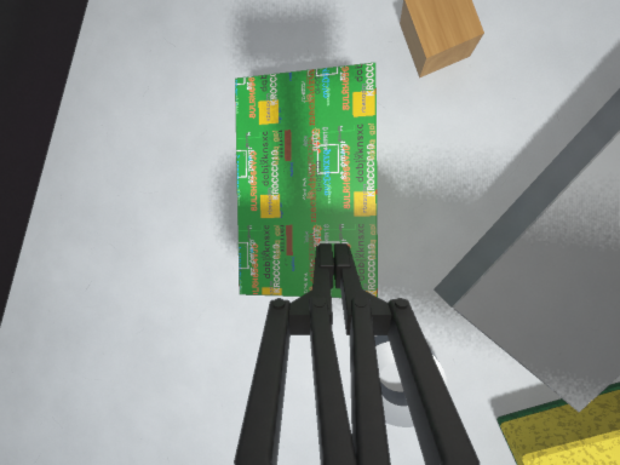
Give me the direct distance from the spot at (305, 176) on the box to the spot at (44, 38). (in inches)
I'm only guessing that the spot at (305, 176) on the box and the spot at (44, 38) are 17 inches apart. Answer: 13.9
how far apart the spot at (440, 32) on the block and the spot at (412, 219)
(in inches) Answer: 5
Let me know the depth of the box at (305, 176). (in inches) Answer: 6.2
